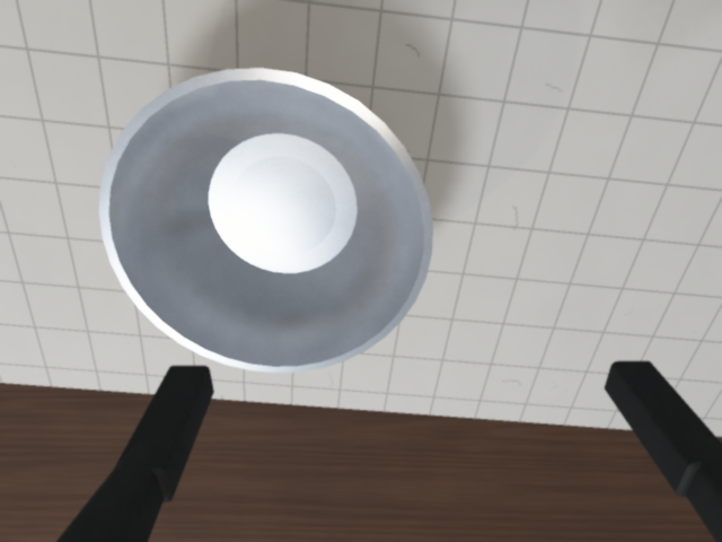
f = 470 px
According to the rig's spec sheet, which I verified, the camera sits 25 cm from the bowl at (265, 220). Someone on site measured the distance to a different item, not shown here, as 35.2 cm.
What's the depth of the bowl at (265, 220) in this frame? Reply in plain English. According to the information above, 25 cm.
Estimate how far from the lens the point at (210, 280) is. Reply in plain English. It's 25.2 cm away.
